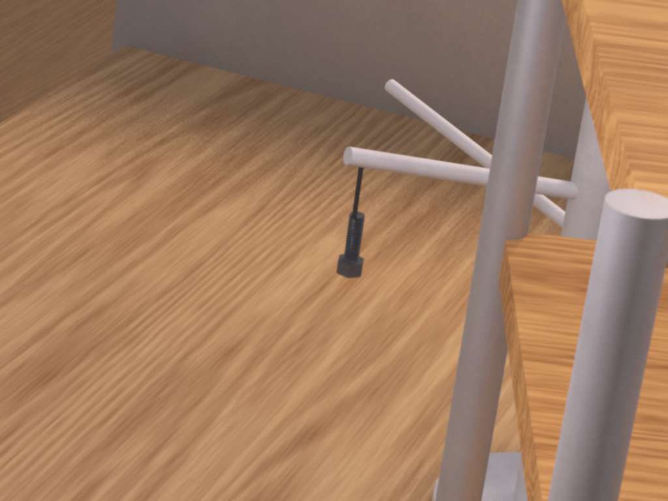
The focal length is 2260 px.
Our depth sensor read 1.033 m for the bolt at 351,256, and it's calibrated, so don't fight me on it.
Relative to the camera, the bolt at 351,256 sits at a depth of 1.033 m.
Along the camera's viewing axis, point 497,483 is 1.154 m out.
